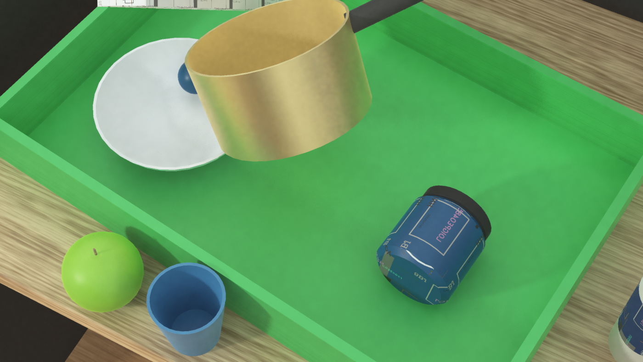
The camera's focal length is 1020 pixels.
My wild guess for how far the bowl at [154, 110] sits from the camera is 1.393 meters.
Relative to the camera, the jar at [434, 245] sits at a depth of 0.977 meters.
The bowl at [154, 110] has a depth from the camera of 1.158 meters.
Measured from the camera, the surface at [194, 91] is 1.144 meters away.
